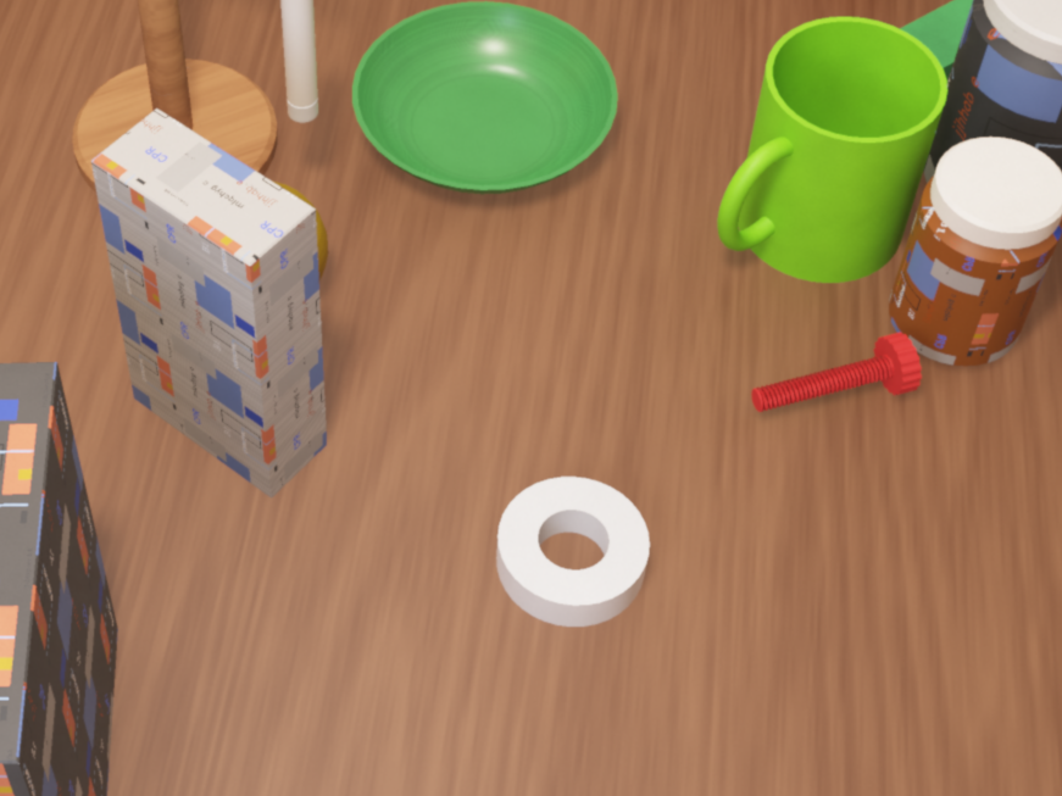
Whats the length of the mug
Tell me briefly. Along its longest axis, the mug measures 5.2 inches.
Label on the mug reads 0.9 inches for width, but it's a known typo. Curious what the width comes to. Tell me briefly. Width-wise, the mug comes in at 3.2 inches.
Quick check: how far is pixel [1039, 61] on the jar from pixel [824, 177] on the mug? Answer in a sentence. Measured in 3D, the distance from pixel [1039, 61] on the jar to pixel [824, 177] on the mug is 4.3 inches.
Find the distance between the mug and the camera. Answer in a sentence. In camera coordinates, the mug has a depth of 36.3 inches.
